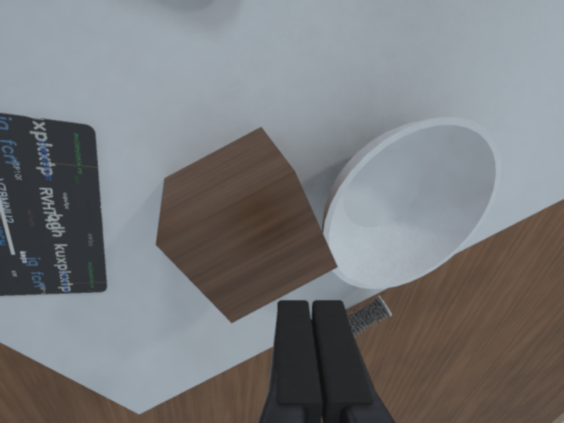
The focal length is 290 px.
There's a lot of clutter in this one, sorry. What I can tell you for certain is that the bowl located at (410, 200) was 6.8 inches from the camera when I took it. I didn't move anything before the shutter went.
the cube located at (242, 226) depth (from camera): 3.8 inches.
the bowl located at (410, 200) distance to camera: 6.8 inches.
